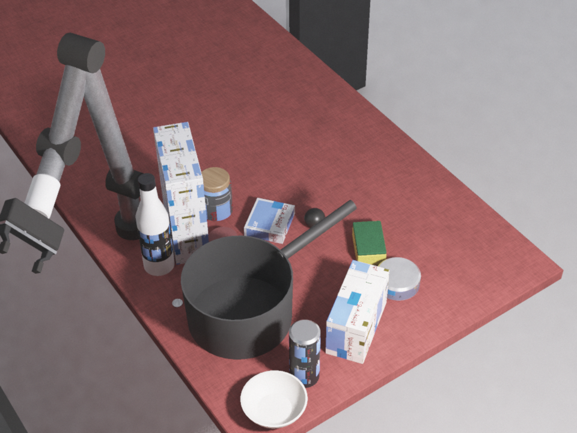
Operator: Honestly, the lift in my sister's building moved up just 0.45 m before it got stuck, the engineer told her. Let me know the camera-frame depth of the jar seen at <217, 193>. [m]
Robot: 2.03
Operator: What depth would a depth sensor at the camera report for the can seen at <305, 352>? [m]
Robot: 1.73
